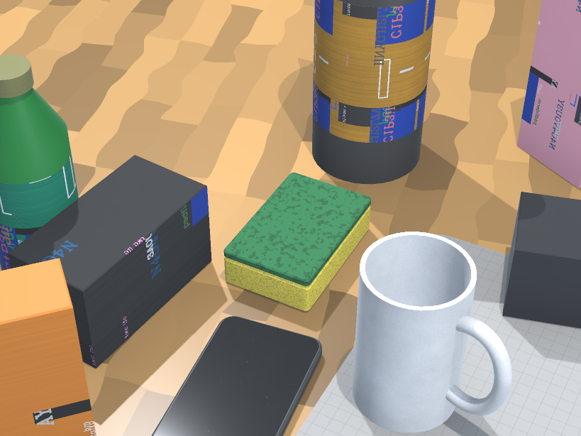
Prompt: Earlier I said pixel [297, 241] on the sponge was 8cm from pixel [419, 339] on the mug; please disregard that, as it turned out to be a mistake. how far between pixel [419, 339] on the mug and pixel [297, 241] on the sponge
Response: Around 17cm

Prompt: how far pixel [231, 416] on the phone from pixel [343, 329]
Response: Around 11cm

